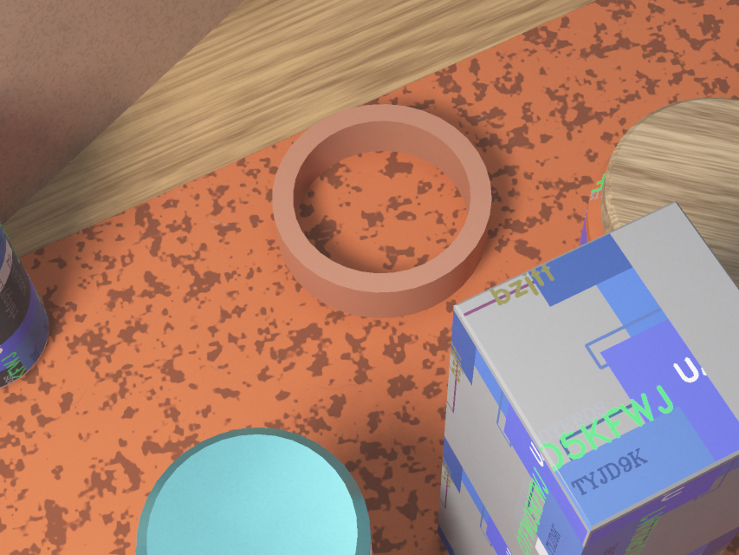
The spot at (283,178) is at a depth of 588mm.
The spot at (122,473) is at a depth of 553mm.
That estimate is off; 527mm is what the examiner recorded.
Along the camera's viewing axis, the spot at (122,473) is 527mm out.
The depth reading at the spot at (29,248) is 574mm.
